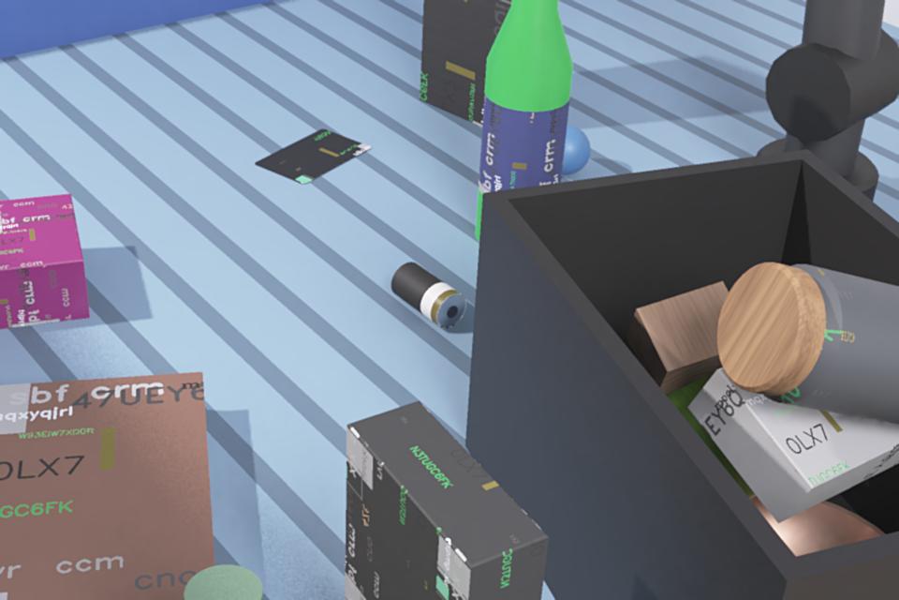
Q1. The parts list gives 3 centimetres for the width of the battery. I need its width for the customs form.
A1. 3 centimetres

